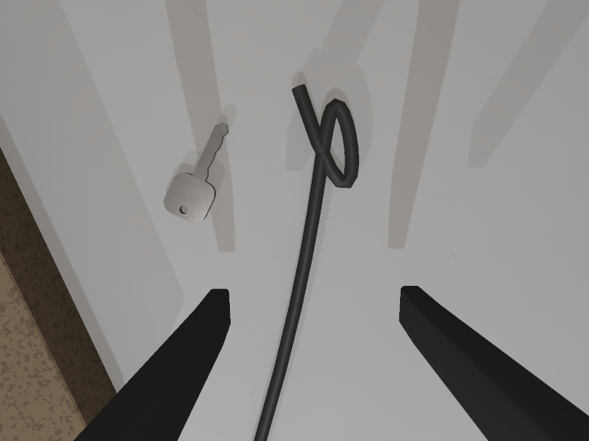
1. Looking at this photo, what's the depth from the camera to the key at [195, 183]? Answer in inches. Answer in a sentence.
Measured from the camera, the key at [195, 183] is 6.5 inches away.
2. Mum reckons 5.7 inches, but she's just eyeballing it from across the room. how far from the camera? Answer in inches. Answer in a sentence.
Seen from the camera, the key at [195, 183] lies at a depth of 6.5 inches.
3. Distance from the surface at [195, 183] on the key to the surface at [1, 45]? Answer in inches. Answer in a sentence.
The direct distance between the surface at [195, 183] on the key and the surface at [1, 45] works out to 4.1 inches.
